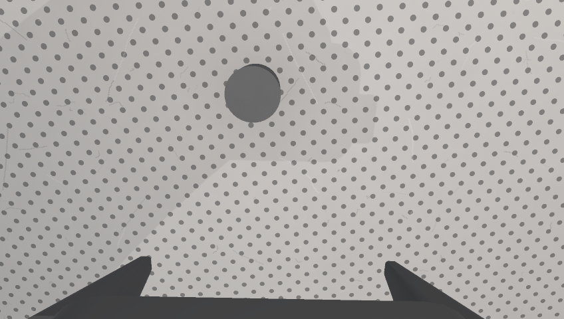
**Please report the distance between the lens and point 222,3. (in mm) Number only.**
237

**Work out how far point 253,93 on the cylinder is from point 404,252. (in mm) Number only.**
186

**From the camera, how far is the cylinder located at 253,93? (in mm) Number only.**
218

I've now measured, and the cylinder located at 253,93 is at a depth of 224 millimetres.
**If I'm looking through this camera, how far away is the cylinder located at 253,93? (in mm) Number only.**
224

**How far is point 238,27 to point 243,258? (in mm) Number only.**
187

